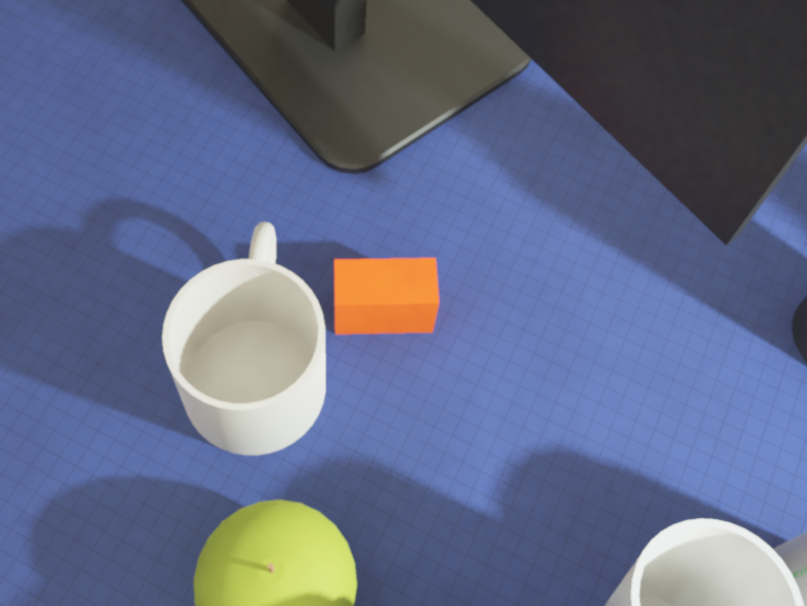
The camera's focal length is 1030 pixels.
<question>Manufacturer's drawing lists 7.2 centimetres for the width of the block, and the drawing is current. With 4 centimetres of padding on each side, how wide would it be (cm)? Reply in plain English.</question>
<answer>It works out to 15.2 centimetres.</answer>
